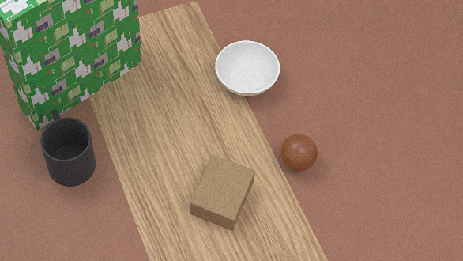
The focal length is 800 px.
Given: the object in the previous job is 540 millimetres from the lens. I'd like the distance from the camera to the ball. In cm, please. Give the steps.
True span ≈ 5.5 cm
Edge pixels: (280, 152), (317, 152)
Apparent span = 317 − 280 = 37 px
Depth = focal length × true span ÷ apparent span = 800 × 5.5 ÷ 37 = 118.9 cm
